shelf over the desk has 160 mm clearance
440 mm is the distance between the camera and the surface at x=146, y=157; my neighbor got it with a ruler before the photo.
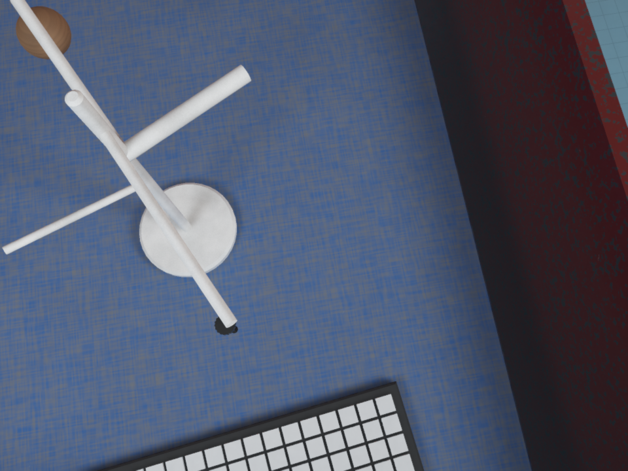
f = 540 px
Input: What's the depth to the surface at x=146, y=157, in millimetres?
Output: 440 mm.
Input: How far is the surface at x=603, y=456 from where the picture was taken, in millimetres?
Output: 401 mm.
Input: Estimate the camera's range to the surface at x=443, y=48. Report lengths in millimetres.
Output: 601 mm.
